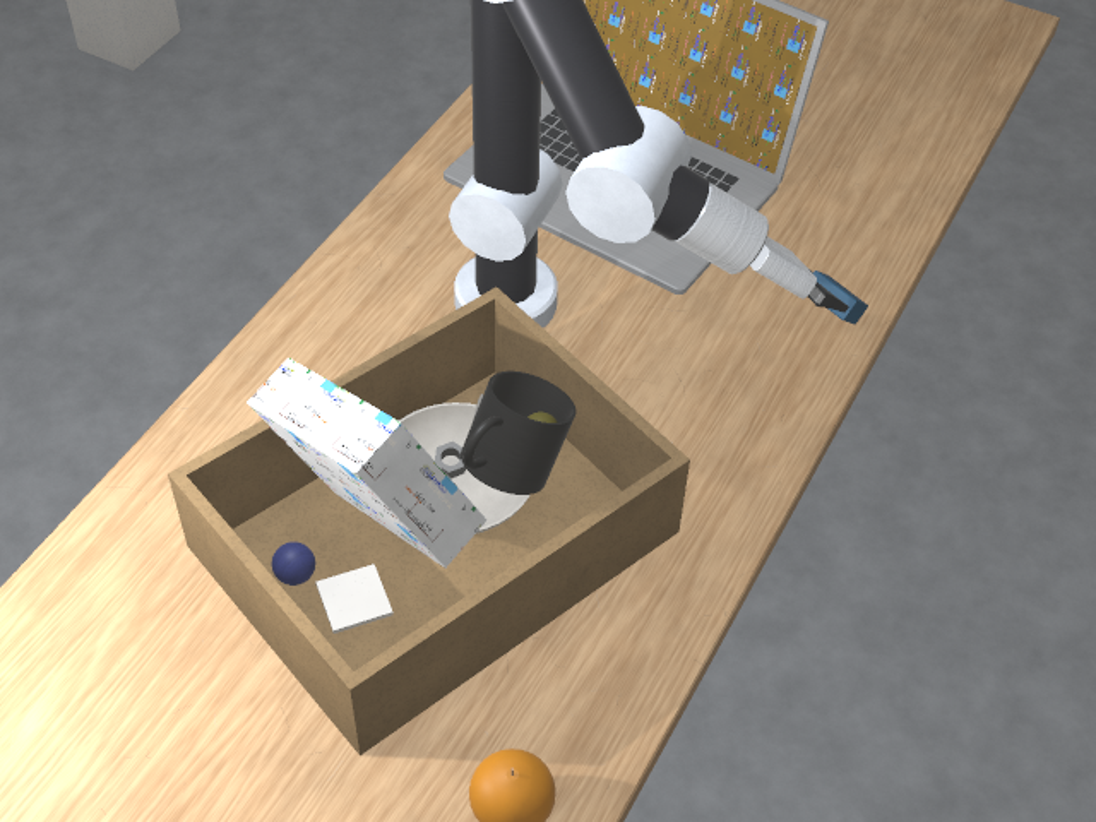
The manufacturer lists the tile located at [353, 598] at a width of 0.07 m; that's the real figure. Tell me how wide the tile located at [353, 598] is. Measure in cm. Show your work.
Real size = 7.0 cm (your figure)
No estimate is needed, so the answer is 7.0 cm.
